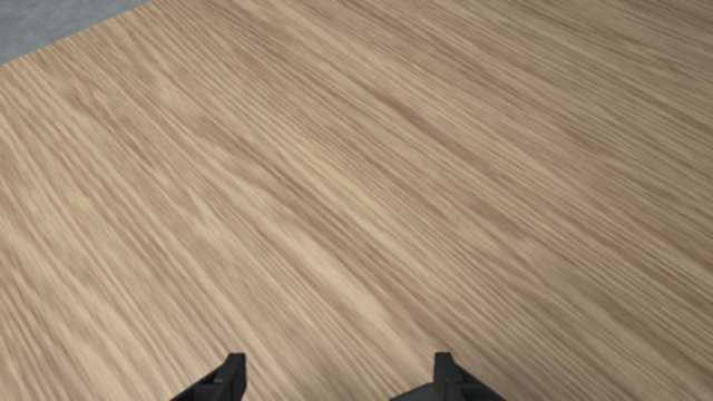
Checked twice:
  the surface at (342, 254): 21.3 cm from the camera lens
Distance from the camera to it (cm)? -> 21.3 cm.
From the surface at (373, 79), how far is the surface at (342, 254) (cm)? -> 15.4 cm.
